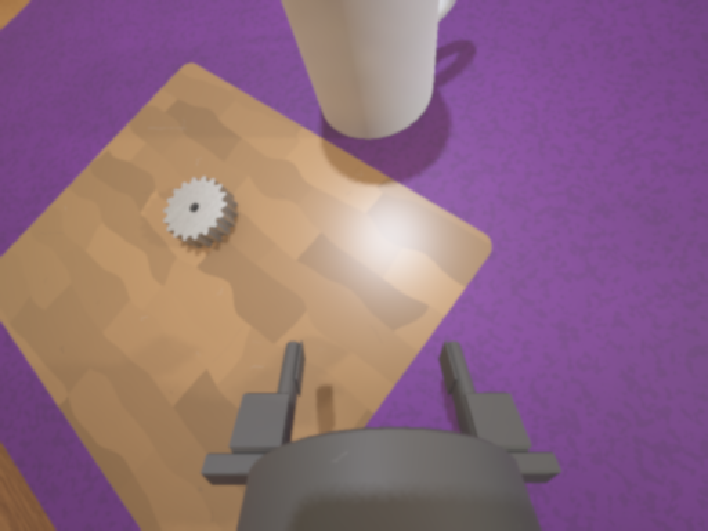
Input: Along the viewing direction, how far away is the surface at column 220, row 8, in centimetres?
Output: ~27.5 cm
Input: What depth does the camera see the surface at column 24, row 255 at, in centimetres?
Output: ~23.5 cm
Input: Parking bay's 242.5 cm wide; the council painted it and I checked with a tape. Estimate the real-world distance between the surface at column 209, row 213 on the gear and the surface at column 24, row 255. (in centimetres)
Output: ~16.8 cm
